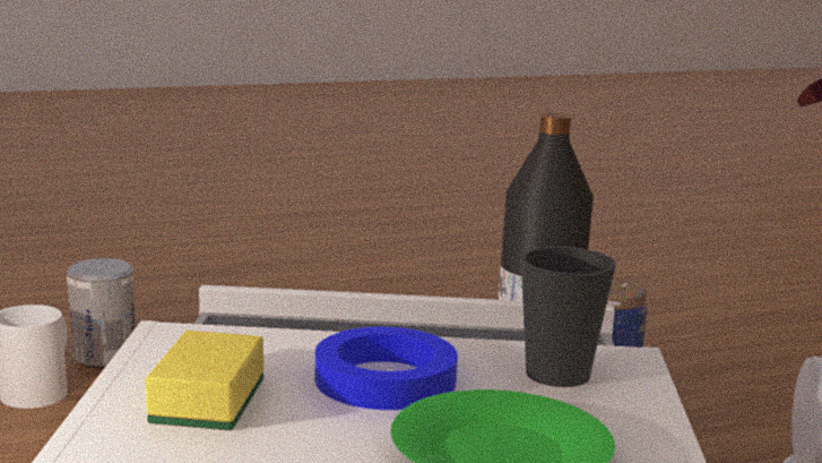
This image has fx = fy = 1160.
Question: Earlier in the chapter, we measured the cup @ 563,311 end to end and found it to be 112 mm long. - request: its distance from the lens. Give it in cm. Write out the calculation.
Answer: Physical size = 11.2 cm (your figure)
Endpoints: (568, 247), (568, 386)
Apparent size = 386 - 247 = 139 px
Depth = focal length * physical size / apparent size = 1160 * 11.2 / 139 = 93.5 cm
